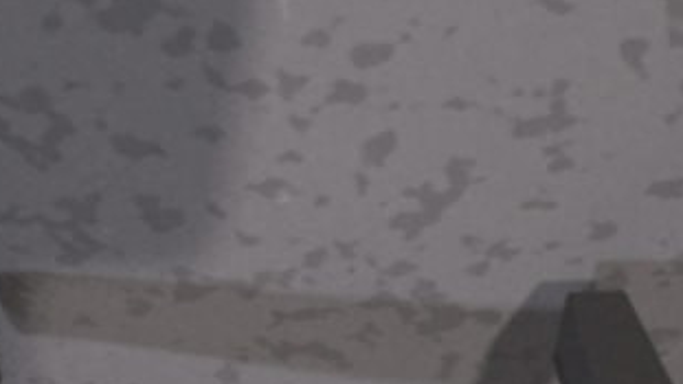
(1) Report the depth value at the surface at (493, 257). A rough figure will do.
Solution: approximately 12 centimetres
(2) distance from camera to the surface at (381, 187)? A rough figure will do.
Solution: approximately 11 centimetres
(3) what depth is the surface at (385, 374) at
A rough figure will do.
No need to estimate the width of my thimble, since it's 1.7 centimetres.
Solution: approximately 14 centimetres
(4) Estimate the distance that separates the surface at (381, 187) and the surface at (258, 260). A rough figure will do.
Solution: approximately 2 centimetres
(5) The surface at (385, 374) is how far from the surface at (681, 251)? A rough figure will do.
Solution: approximately 5 centimetres
